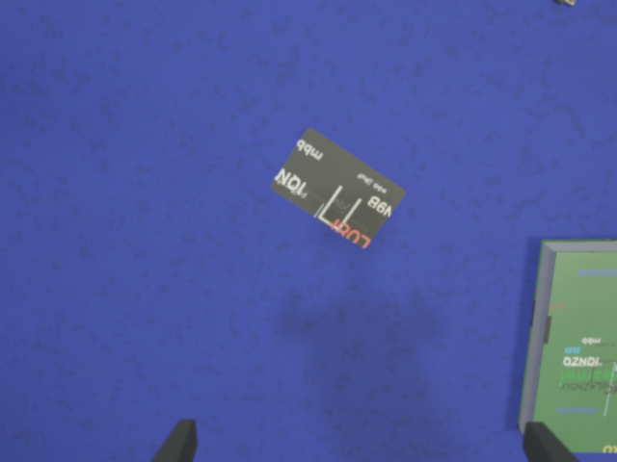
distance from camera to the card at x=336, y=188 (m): 0.381
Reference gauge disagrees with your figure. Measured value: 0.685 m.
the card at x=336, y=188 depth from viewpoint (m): 0.685
